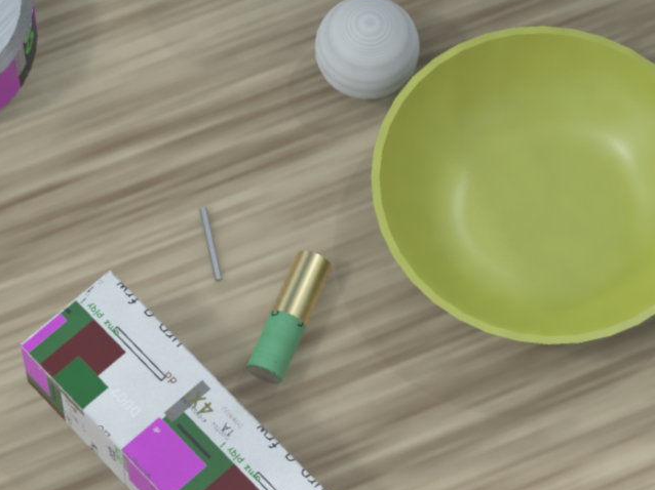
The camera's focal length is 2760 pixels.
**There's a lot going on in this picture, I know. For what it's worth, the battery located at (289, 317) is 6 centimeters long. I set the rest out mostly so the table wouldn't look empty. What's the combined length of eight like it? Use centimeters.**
48

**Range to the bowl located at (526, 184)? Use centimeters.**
121.9

